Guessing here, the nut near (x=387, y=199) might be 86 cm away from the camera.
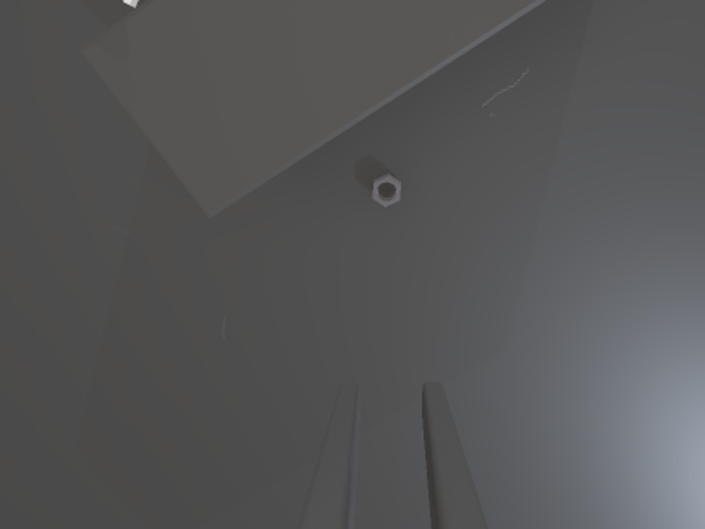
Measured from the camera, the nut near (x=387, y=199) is 22 cm away.
